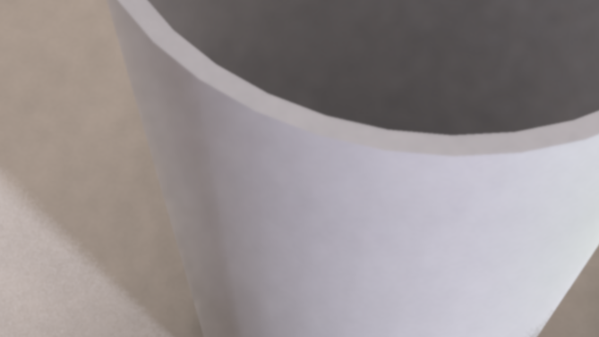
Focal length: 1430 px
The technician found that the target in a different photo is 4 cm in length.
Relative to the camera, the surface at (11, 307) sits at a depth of 27.4 cm.
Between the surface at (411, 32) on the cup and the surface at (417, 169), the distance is 10.1 cm.
